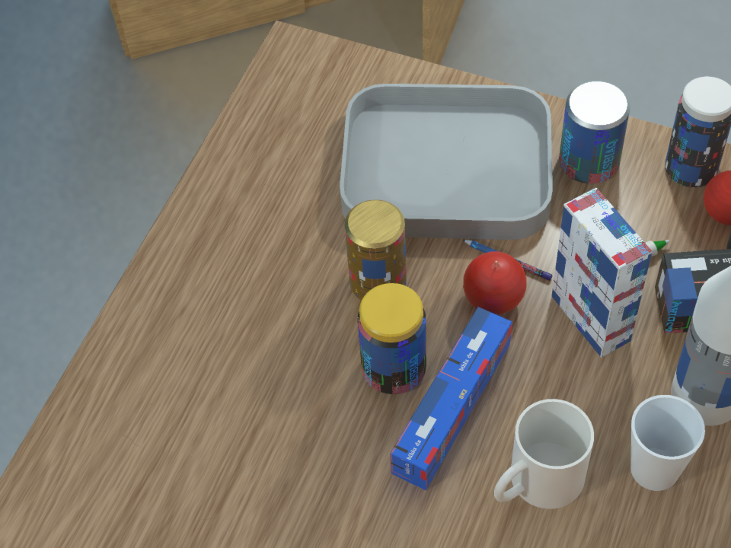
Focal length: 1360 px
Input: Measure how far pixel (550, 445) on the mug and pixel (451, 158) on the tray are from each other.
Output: 0.41 m
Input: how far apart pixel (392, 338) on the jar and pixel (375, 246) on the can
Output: 0.12 m or so.
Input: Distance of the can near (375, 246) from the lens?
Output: Depth: 1.47 m.
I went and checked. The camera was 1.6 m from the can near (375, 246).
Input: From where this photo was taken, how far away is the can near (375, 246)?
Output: That's given as 1.6 m.
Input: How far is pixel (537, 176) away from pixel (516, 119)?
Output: I get 0.1 m.
